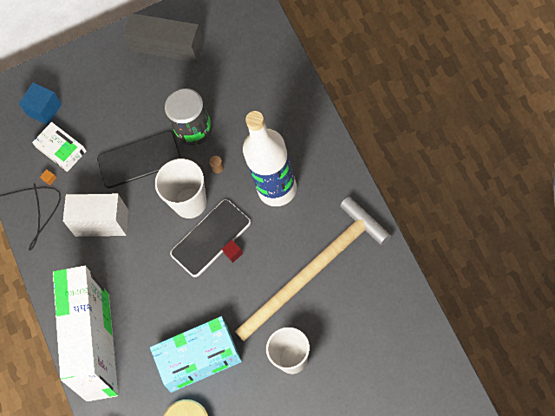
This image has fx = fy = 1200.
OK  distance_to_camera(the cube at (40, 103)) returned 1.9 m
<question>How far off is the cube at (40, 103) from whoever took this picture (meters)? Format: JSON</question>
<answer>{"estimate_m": 1.9}</answer>
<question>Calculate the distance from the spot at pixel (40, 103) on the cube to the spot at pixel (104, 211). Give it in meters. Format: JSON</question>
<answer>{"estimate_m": 0.24}</answer>
